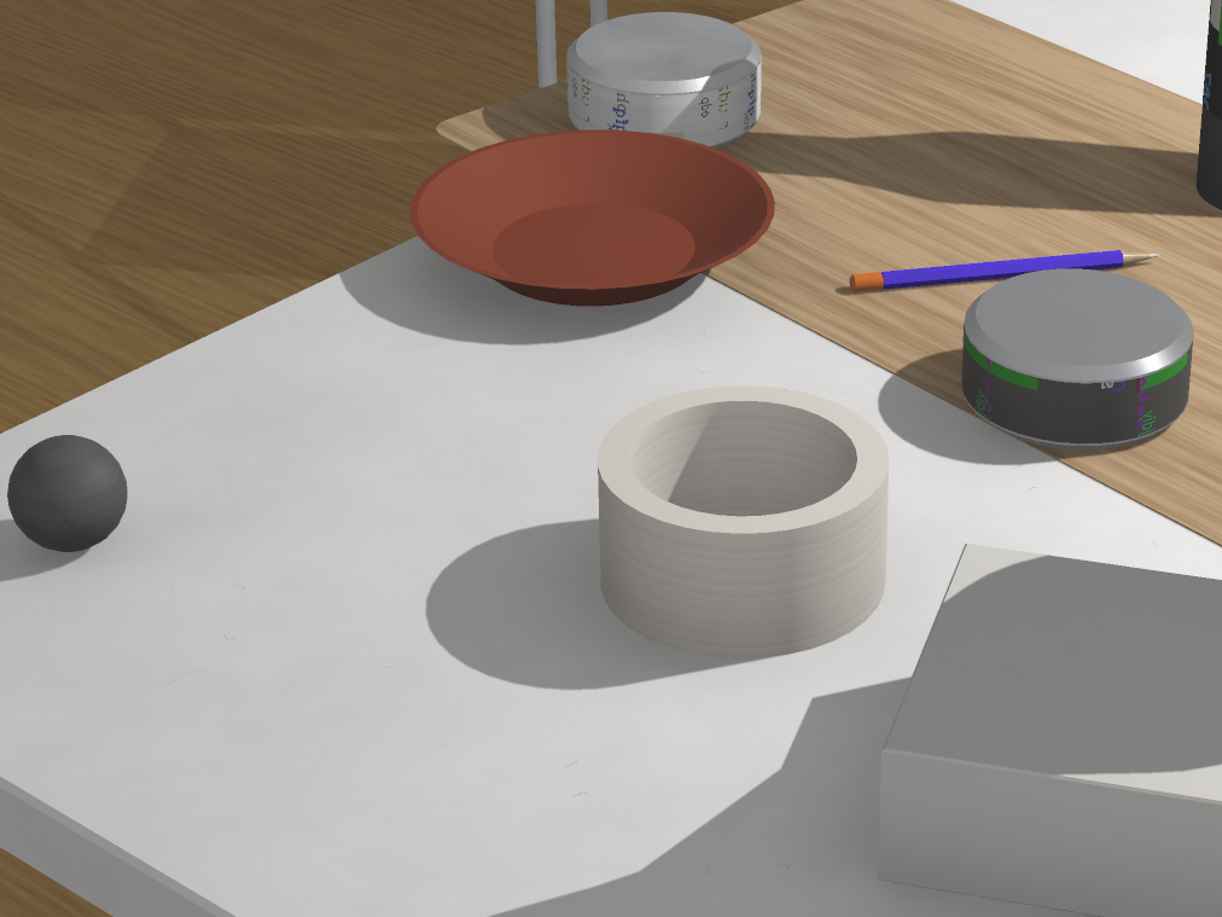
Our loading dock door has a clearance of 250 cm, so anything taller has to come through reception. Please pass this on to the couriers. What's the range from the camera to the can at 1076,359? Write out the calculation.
Physical size ≈ 8.3 cm
Edge pixels: (962, 353), (1190, 365)
Size in the image = √((1190 − 962)² + (365 − 353)²) = 228 px
Focal length ≈ 3160 px
Distance = focal length × physical size ÷ size in the image = 3160 × 8.3 ÷ 228 = 115.0 cm
